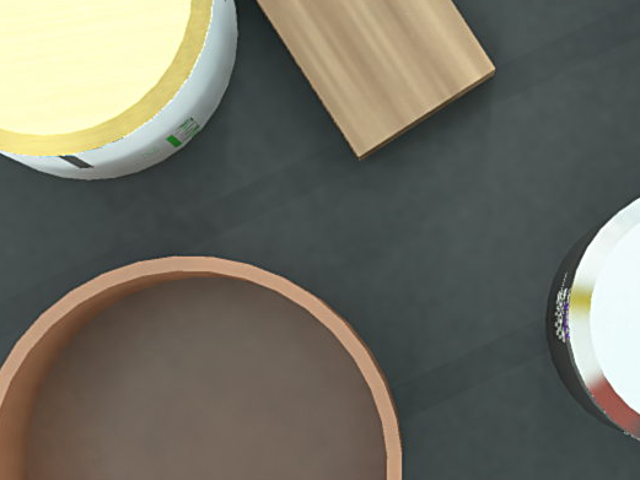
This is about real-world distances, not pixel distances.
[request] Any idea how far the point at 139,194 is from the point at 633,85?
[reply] Estimated: 11.4 cm.
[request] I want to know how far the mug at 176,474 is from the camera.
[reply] It's roughly 91.2 cm from the lens.
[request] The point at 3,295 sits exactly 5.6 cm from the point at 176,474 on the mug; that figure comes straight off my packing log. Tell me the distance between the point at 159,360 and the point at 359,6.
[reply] 9.1 cm
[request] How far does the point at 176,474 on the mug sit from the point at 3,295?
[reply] No need to estimate: it's 5.6 cm.
